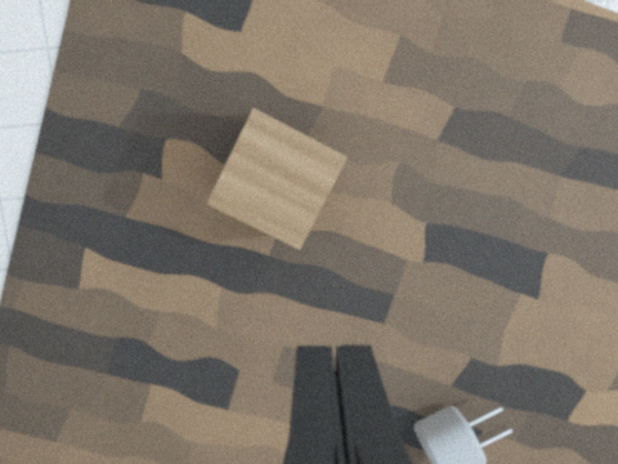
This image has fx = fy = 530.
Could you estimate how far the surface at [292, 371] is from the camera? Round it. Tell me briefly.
Close to 26 cm.
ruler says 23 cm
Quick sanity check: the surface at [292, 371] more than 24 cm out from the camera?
No
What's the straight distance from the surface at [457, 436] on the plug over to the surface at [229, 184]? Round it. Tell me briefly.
14 cm
